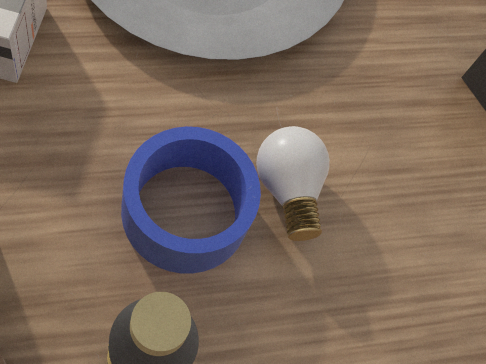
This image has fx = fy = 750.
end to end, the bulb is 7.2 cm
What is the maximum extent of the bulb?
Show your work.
Actual size = 7.2 cm (given)
No estimate is needed, so the answer is 7.2 cm.
